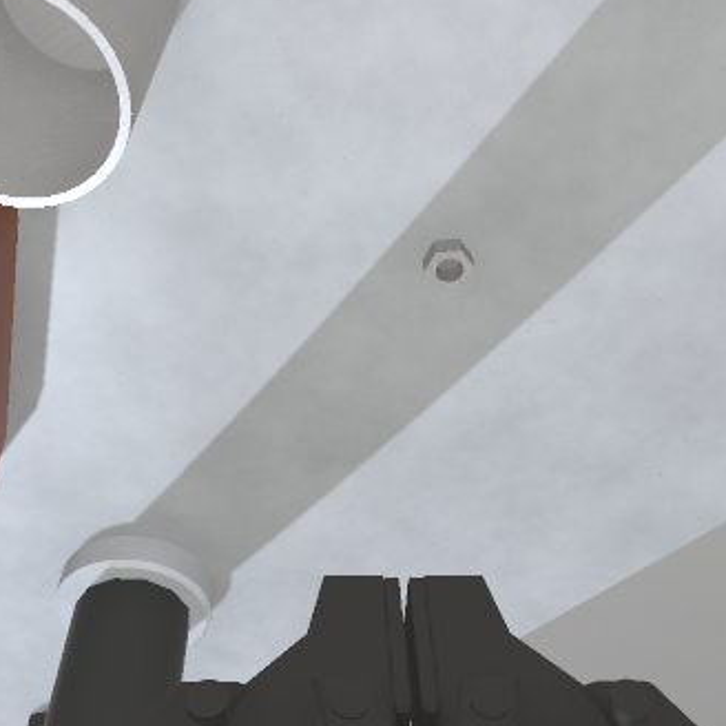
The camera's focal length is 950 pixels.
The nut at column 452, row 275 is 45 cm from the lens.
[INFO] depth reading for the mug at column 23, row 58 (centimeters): 36
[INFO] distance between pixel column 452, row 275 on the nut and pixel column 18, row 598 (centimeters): 36
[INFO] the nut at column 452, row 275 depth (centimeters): 45
